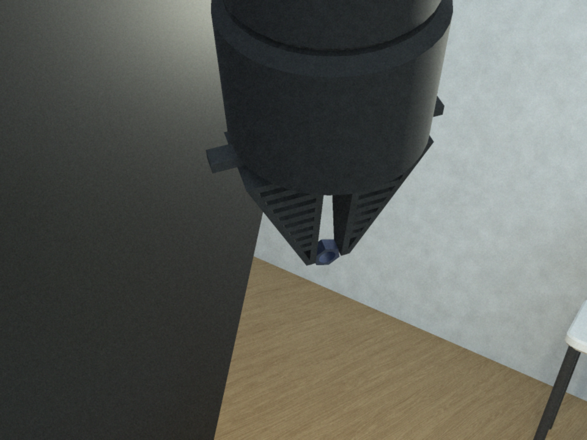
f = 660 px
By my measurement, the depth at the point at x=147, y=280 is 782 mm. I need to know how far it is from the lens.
That's given as 782 mm.
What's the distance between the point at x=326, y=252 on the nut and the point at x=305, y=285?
It comes to 3585 mm.
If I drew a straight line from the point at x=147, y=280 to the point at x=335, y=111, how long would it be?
I get 539 mm.
